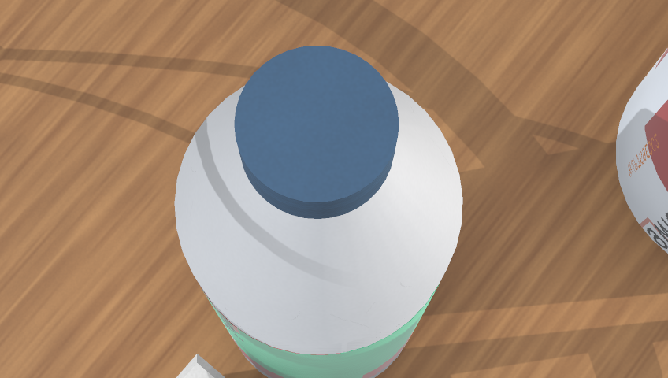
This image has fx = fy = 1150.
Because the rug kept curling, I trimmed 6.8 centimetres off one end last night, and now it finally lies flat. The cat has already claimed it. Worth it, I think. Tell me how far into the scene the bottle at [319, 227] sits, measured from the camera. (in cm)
Around 22.7 centimetres.

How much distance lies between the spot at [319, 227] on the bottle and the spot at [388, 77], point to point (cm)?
Around 19.5 centimetres.

